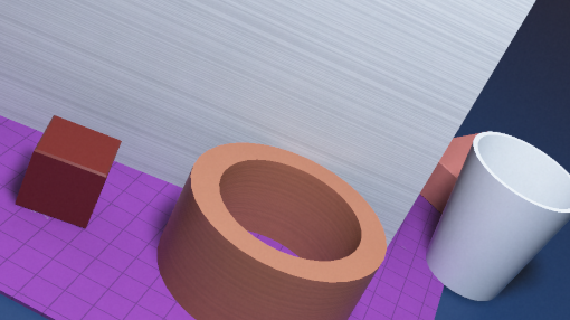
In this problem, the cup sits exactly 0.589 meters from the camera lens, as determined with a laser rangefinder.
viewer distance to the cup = 0.589 meters
